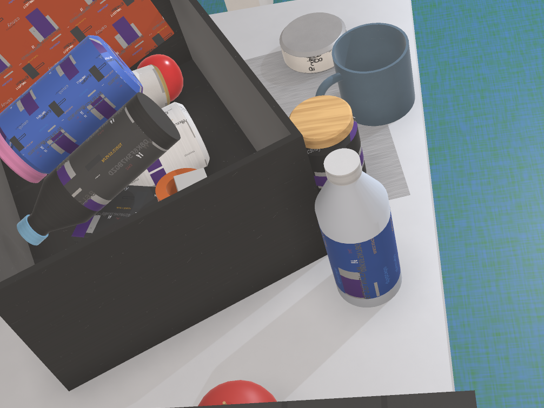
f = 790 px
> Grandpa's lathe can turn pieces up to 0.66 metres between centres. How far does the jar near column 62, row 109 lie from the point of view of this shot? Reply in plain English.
Roughly 0.771 metres from the viewpoint.
